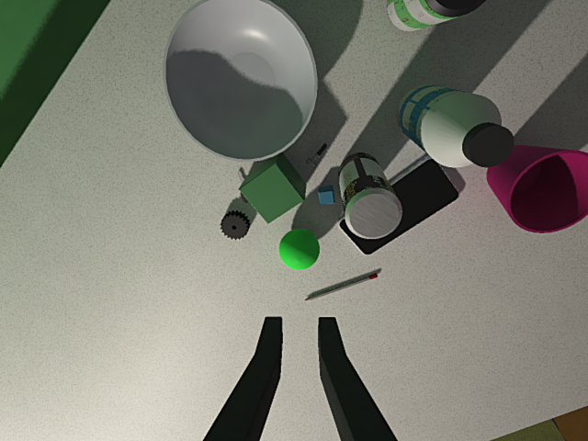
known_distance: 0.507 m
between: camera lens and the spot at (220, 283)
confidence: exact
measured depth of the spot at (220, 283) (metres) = 0.507
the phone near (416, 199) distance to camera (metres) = 0.412
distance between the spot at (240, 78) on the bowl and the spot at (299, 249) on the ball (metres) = 0.214
